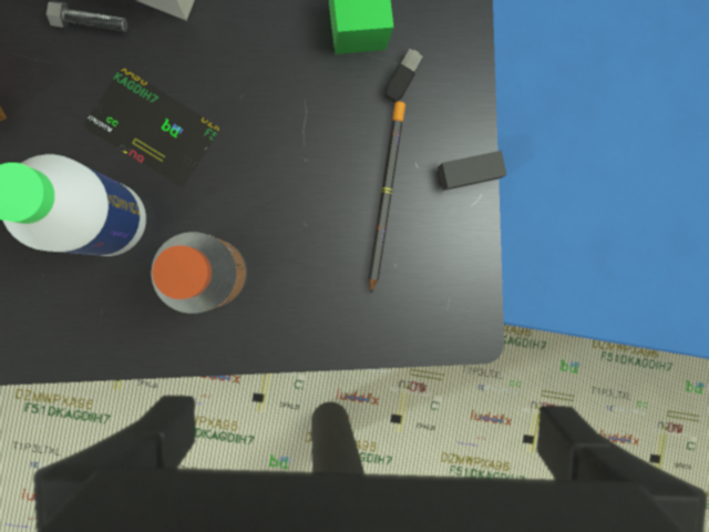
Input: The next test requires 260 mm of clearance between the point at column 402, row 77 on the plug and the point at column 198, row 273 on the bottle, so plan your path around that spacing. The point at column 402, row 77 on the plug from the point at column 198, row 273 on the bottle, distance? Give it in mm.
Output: approximately 225 mm
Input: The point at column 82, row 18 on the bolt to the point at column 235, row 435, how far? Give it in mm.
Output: approximately 1064 mm
